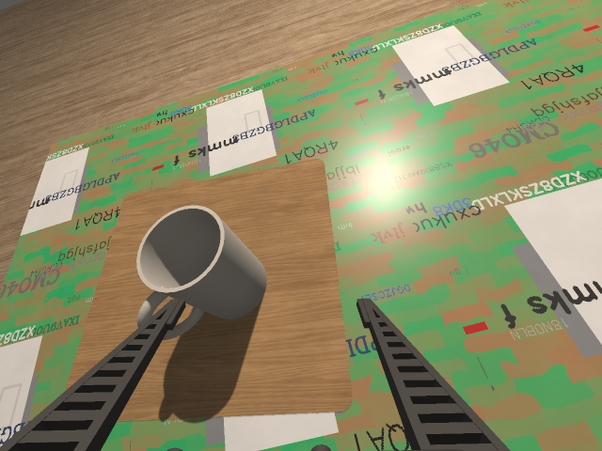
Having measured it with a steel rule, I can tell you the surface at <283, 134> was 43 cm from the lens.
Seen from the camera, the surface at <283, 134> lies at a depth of 43 cm.
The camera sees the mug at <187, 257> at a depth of 29.9 cm.
